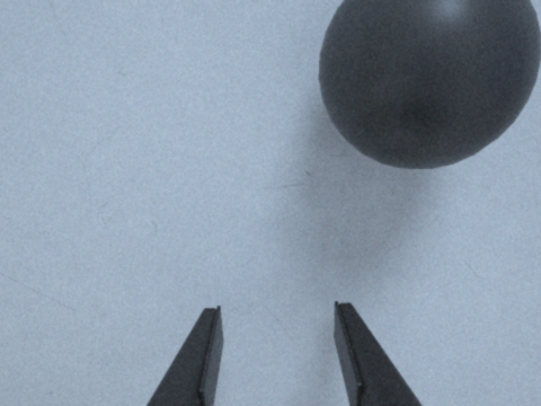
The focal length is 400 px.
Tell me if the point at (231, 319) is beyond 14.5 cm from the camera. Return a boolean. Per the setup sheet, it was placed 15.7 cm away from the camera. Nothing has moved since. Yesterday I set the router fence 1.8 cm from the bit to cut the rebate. True
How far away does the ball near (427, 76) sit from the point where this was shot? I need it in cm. About 8 cm
